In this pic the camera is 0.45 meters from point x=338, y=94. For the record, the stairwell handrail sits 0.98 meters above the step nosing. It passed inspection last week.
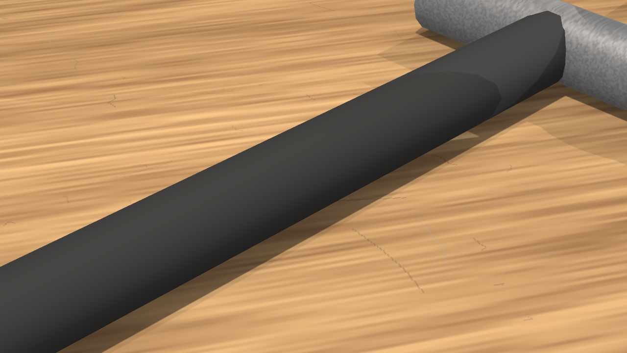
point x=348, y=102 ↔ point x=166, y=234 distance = 0.09 meters.
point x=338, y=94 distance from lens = 0.45 meters.
